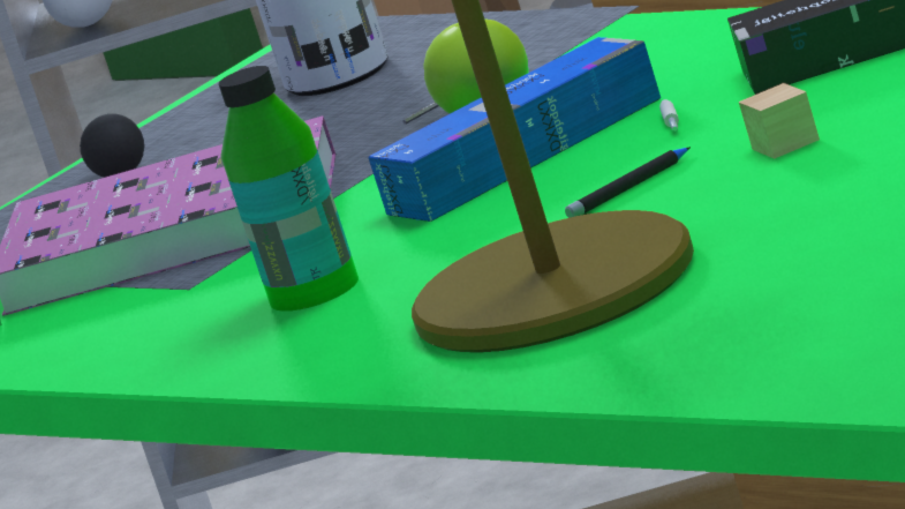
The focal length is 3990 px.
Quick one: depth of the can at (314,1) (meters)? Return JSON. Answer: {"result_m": 2.65}
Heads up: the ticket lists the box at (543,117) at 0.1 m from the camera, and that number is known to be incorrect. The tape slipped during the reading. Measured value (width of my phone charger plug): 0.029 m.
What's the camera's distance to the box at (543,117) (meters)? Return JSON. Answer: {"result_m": 2.38}
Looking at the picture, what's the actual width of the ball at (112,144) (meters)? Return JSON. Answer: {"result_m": 0.04}
